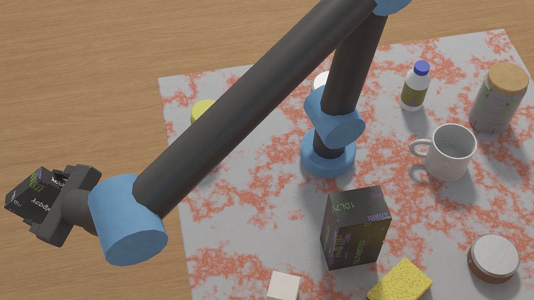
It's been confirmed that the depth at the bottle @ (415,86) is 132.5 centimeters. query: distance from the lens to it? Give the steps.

Distance = 132.5 cm (given)
So the depth is 132.5 cm.
